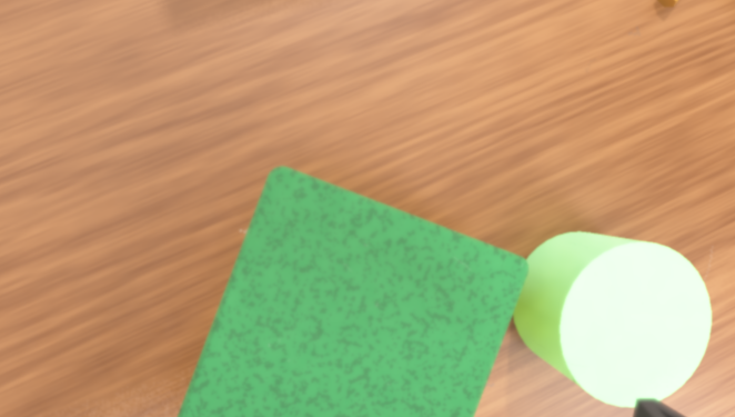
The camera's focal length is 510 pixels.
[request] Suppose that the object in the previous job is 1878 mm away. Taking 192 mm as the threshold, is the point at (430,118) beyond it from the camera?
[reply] no
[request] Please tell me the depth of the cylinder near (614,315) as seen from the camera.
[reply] ~114 mm
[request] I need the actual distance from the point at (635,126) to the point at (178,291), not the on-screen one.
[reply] ~133 mm
